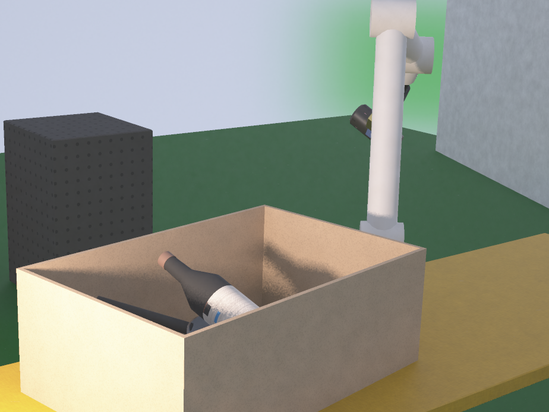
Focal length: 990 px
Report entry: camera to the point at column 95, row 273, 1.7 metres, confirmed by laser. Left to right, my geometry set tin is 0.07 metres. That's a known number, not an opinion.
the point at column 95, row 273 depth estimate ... 1.7 metres.
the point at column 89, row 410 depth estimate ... 1.51 metres.
